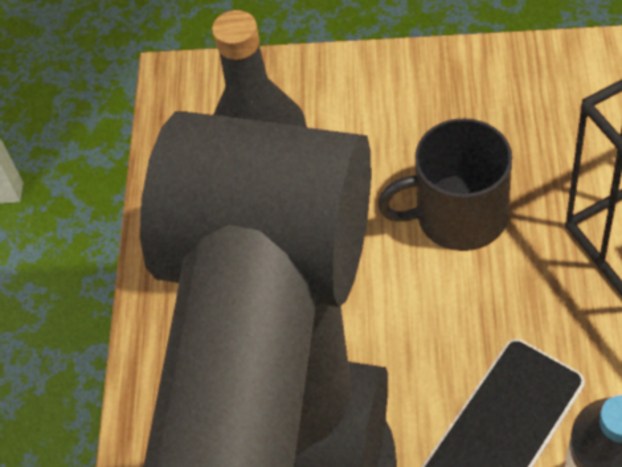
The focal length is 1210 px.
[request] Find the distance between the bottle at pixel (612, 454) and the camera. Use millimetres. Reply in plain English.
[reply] 846mm or so.
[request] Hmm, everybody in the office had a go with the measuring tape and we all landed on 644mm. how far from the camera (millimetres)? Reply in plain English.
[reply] From what you told me, 644mm.
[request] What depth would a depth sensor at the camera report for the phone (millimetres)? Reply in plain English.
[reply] It's 739mm away.
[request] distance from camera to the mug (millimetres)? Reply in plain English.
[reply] 847mm from the camera.
